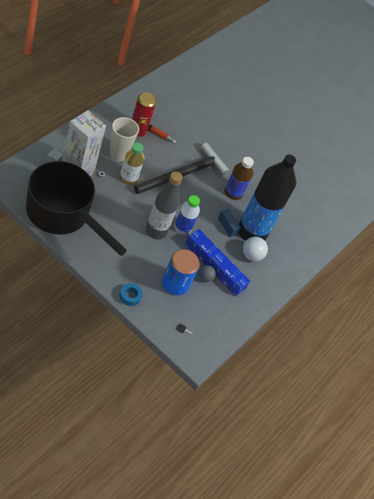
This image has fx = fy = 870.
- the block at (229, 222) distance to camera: 7.8 feet
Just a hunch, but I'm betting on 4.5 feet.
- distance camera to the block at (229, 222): 7.8 feet
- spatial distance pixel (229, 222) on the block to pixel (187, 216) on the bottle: 0.5 feet
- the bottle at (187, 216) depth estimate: 7.5 feet
